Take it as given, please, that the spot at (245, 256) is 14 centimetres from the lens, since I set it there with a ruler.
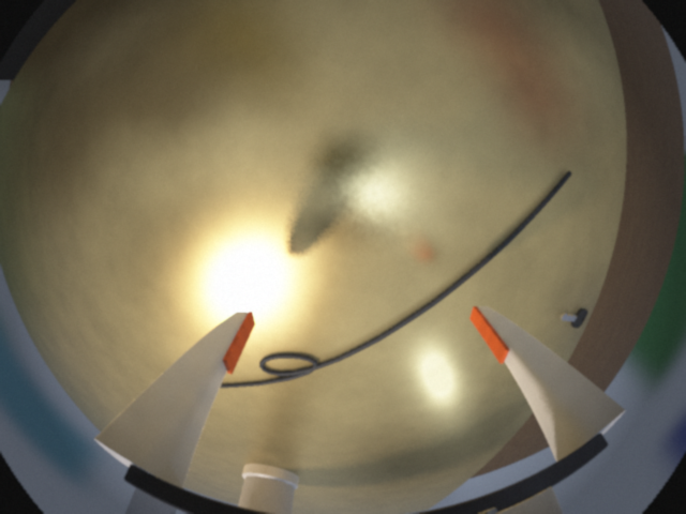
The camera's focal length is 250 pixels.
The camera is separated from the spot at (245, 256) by 14 centimetres.
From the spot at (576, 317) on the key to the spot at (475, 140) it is 20.4 centimetres.
